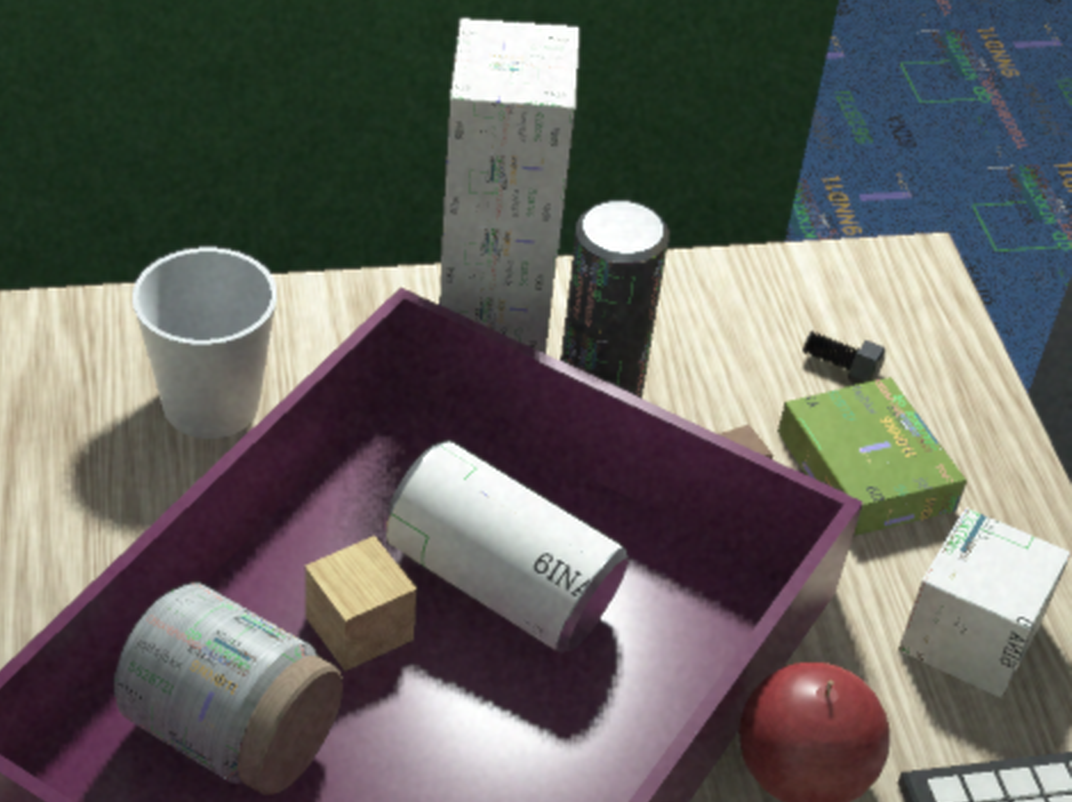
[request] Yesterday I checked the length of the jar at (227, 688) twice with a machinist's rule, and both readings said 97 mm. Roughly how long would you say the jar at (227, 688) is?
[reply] 97 mm end to end.
